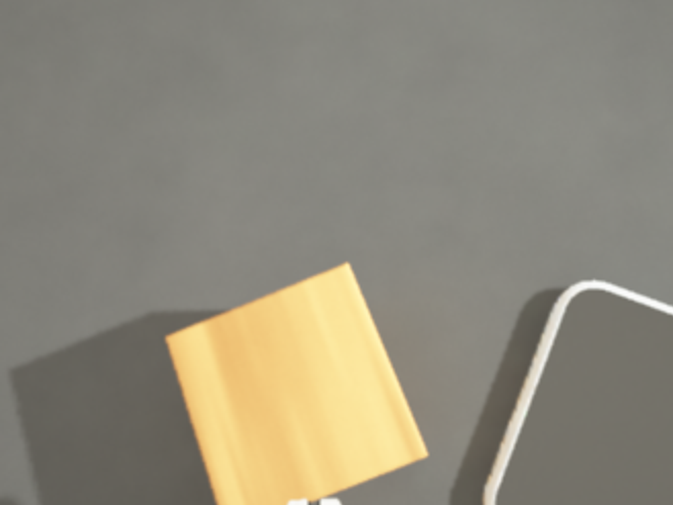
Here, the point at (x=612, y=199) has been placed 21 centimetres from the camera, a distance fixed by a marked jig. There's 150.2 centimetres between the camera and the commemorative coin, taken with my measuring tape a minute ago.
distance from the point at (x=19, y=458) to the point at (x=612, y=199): 21.5 centimetres.
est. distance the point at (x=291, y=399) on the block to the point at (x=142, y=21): 17.6 centimetres.
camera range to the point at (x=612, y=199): 21 centimetres.
